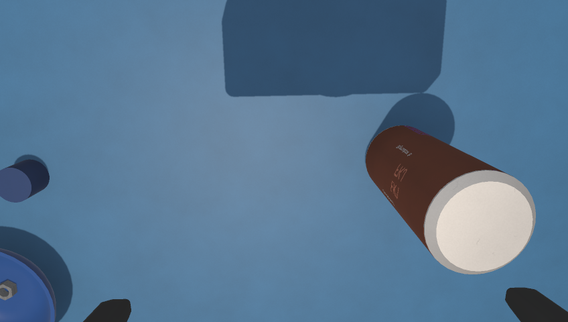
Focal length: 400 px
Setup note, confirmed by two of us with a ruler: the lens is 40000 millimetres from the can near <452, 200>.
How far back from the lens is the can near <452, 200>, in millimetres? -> About 181 millimetres, going by the photo. Is 40000 millimetres a typo?
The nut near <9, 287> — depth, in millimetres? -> Approx. 323 millimetres
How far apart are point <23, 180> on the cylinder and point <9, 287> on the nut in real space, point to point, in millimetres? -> Approx. 101 millimetres
